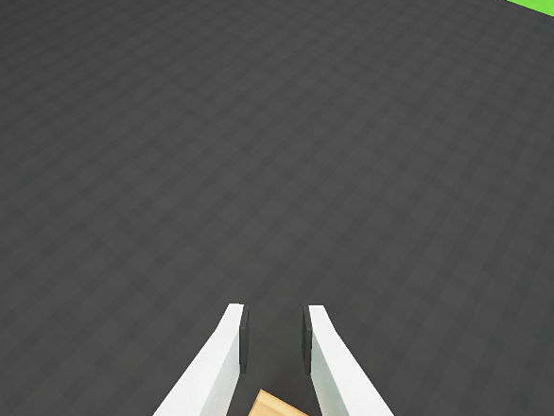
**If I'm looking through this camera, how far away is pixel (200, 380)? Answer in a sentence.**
It's roughly 0.095 metres from the lens.

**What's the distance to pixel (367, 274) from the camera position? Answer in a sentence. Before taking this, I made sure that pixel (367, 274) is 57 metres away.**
It looks closer to 0.342 metres, so I'd double-check that 57 metres.

